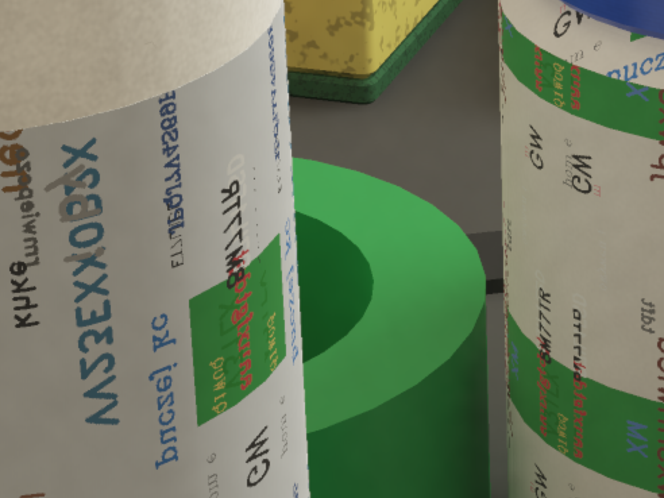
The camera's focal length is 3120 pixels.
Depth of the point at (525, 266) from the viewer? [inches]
19 inches
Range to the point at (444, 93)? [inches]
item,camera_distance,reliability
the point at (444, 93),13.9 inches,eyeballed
28.1 inches
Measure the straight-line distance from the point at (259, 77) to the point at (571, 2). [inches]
4.2 inches
